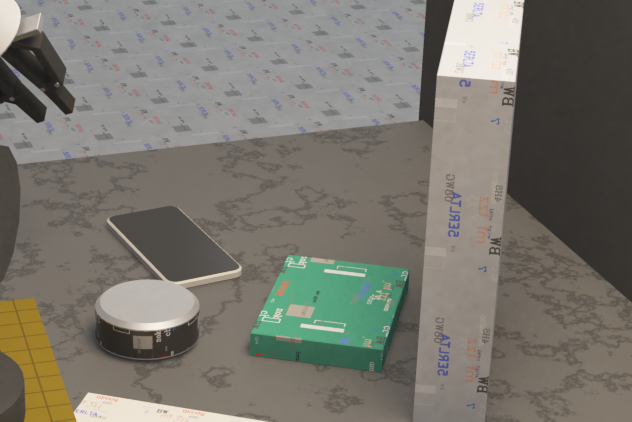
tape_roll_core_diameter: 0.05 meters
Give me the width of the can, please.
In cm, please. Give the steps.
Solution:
Depth ≈ 139.4 cm
Edge pixels: (95, 320), (199, 320)
Size in pixels = 199 - 95 = 104 px
Focal length ≈ 1720 px
Physical size = depth · size in pixels / focal length = 139.4 · 104 / 1720 = 8.4 cm
